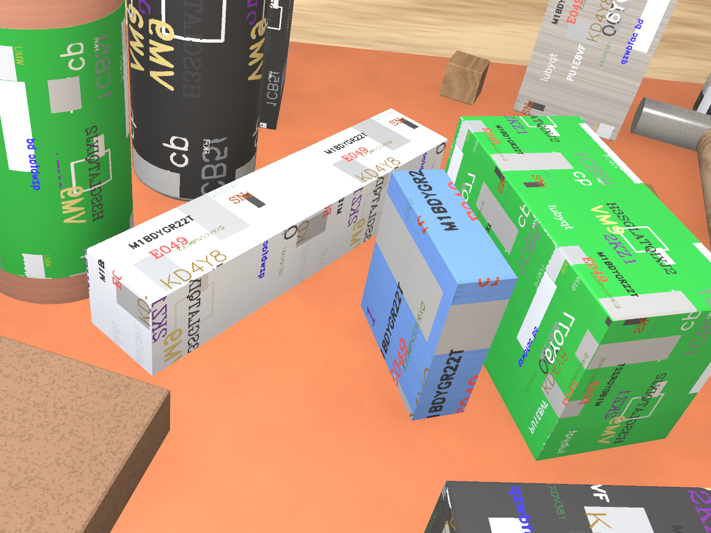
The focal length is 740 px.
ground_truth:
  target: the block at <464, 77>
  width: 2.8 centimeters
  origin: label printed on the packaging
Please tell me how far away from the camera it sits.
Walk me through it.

Physical size: about 2.8 cm, as given
Edges: (445, 71), (483, 83)
Apparent size = sqrt((483 - 445)^2 + (83 - 71)^2) = 40 px
Depth = focal length * physical size / apparent size = 740 * 2.8 / 40 = 51.8 cm
